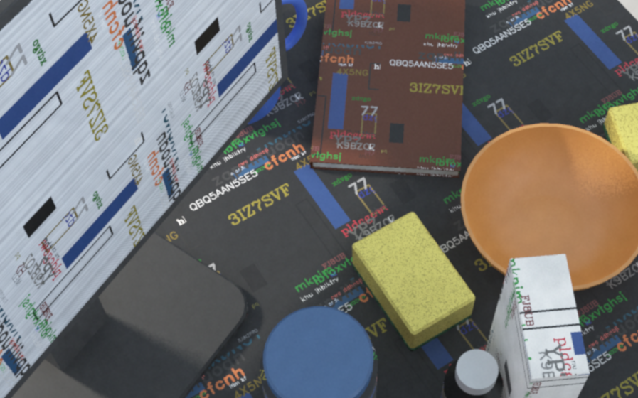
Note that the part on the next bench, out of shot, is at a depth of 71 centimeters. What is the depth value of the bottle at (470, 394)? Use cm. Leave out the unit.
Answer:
84.1
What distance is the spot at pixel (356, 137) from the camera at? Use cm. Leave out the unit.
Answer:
102.7
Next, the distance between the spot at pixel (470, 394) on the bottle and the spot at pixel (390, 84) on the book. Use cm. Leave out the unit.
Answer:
32.7
